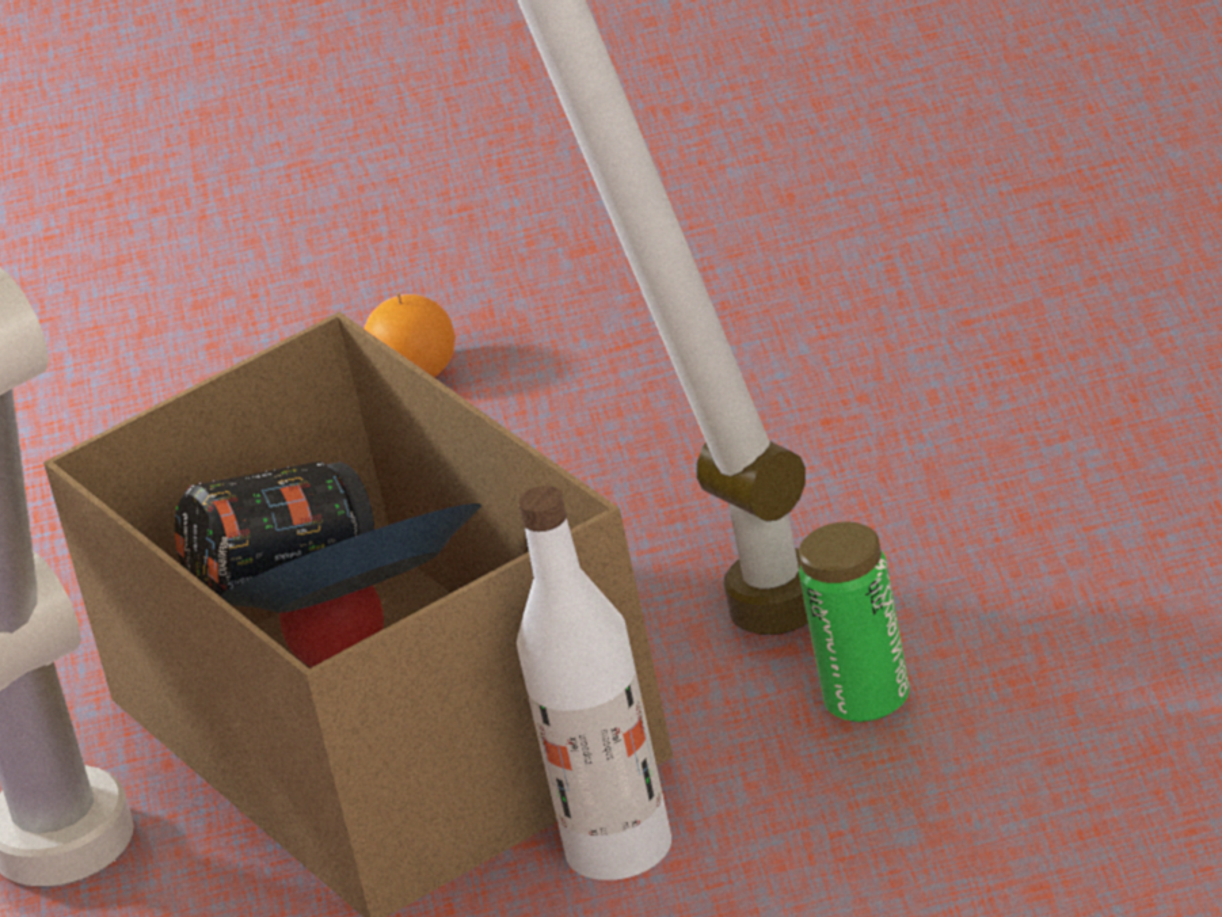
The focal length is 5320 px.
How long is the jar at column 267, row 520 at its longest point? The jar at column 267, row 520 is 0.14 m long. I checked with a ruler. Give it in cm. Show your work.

True size = 14.0 cm (your figure)
There's nothing to calculate: the length is 14.0 cm.
